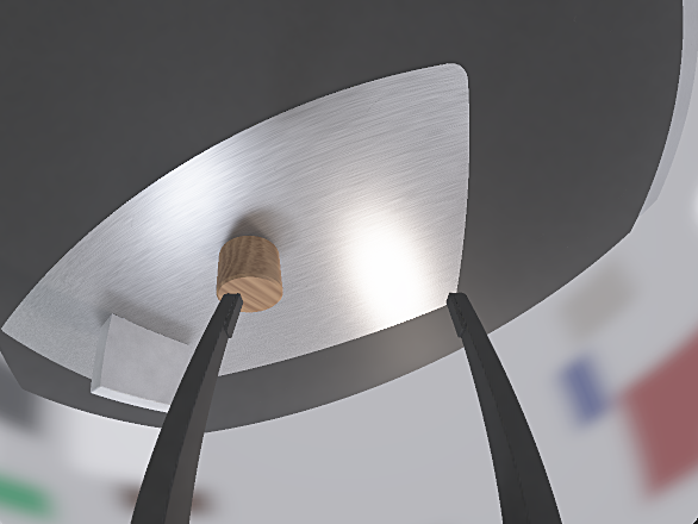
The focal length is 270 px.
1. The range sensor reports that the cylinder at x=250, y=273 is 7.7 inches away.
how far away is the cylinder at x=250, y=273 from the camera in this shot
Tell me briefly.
7.7 inches.
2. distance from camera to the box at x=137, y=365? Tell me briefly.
10 inches from the camera.
